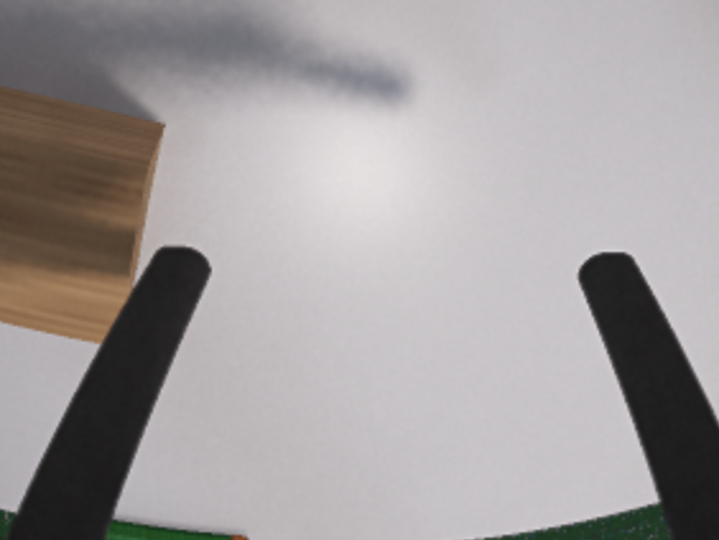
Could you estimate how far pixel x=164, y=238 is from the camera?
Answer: 6 inches
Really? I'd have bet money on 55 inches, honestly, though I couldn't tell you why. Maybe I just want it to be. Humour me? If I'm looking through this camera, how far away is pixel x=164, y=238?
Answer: 6 inches
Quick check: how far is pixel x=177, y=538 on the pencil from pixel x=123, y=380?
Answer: 7 inches
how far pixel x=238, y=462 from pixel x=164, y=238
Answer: 4 inches
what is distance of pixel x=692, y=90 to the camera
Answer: 7 inches
